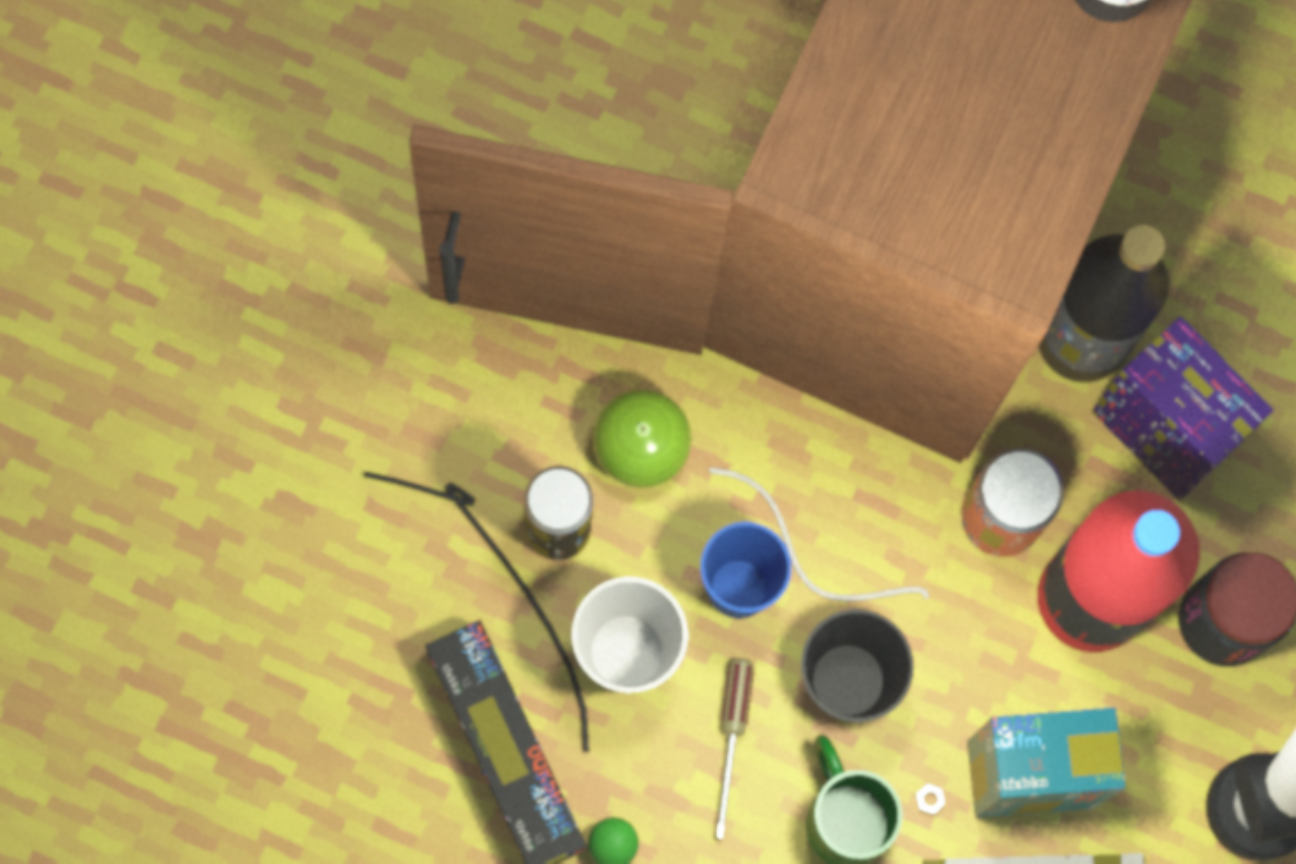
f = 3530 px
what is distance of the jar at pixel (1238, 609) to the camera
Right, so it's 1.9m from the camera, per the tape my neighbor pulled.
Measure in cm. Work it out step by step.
Distance = 190.0 cm (your figure)
So the depth is 190.0 cm.
